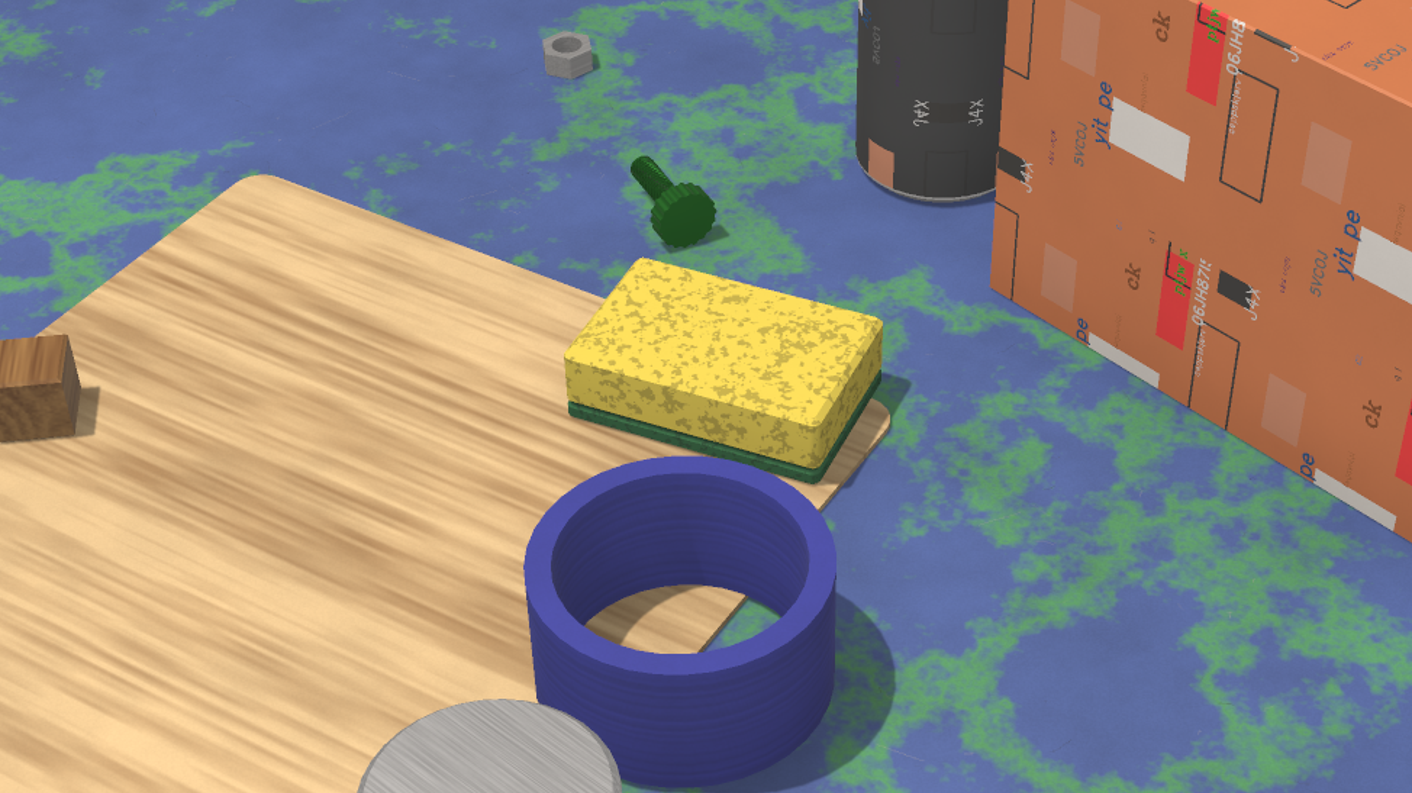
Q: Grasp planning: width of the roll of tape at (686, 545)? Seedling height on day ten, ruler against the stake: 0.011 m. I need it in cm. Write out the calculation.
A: Depth ≈ 68.7 cm
Opposite edges: (529, 621), (834, 621)
Apparent span = 834 - 529 = 305 px
Focal length ≈ 2390 px
Actual span = depth * apparent span / focal length = 68.7 * 305 / 2390 = 8.8 cm
